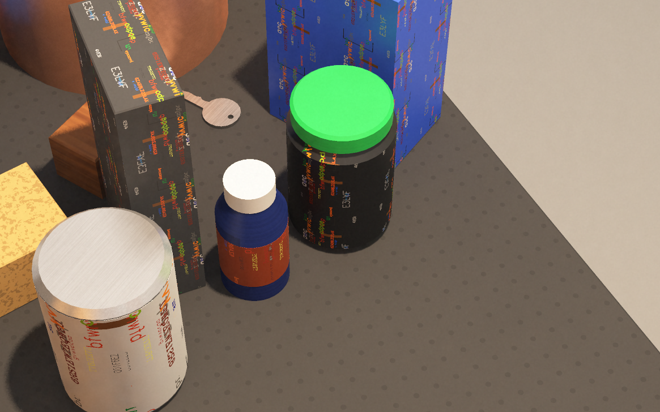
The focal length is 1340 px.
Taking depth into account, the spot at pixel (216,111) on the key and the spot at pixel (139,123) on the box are 22.1 centimeters apart.
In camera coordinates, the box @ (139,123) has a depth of 69.8 centimeters.
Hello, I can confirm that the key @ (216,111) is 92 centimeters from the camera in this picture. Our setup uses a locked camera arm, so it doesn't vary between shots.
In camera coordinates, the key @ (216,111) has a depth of 92 centimeters.
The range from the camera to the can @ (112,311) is 68.8 centimeters.
